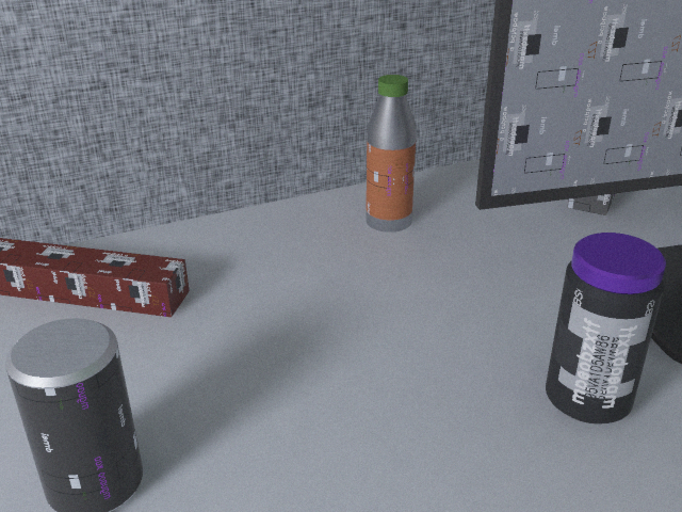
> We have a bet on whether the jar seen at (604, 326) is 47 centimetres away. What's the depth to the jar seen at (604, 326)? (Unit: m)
0.529 metres
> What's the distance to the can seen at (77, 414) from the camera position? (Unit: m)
0.461 metres
